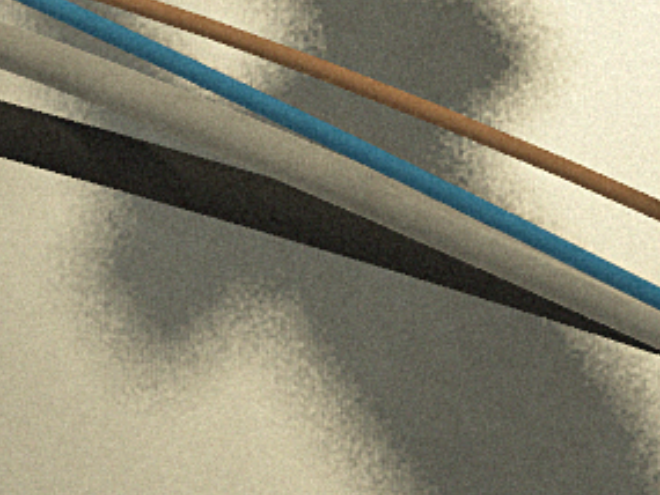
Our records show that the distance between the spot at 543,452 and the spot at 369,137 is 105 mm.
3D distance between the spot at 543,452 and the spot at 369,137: 105 mm
